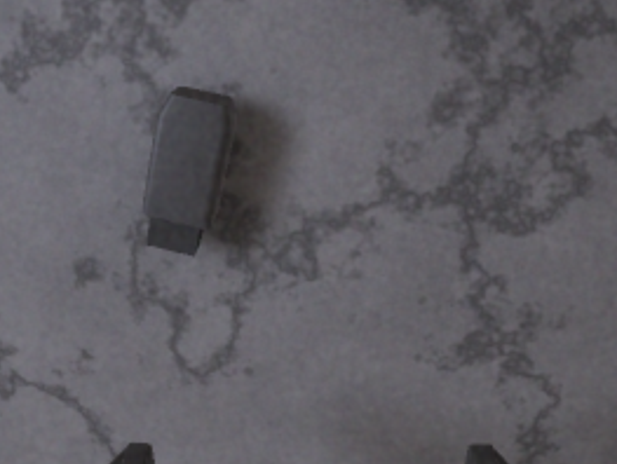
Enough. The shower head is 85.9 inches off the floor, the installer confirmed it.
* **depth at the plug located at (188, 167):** 7.2 inches
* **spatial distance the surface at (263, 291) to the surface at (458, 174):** 2.7 inches
